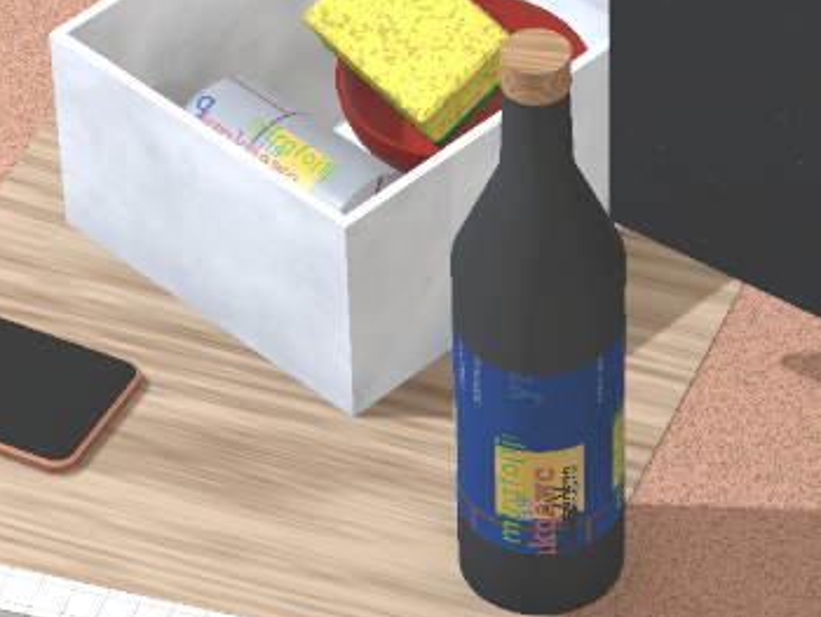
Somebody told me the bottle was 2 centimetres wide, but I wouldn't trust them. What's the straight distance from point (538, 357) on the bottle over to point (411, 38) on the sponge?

About 32 centimetres apart.

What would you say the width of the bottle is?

Around 7 centimetres across.

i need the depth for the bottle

Its depth is about 230 centimetres.

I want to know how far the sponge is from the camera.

The sponge sits about 257 centimetres away.

